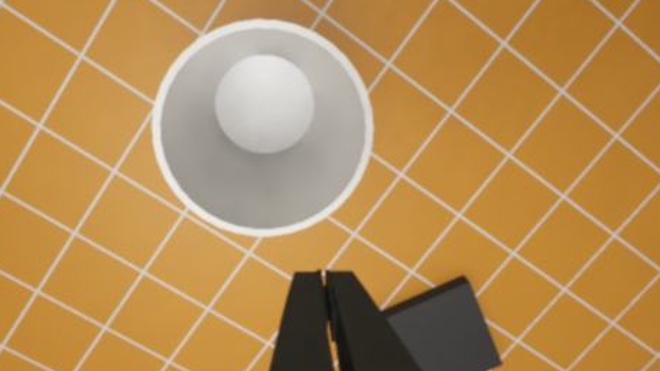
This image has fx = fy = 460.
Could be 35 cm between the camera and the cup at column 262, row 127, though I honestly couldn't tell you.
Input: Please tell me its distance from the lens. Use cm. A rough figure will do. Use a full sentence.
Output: Measured from the camera, the cup at column 262, row 127 is 27 cm away.
